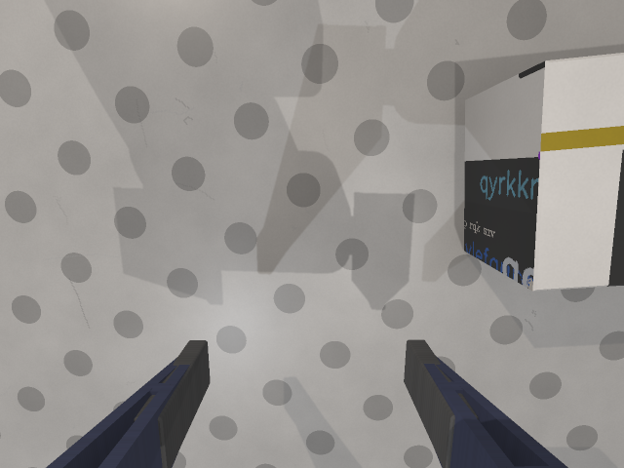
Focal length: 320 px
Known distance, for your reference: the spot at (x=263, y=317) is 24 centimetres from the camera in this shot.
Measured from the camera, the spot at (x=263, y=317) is 24 centimetres away.
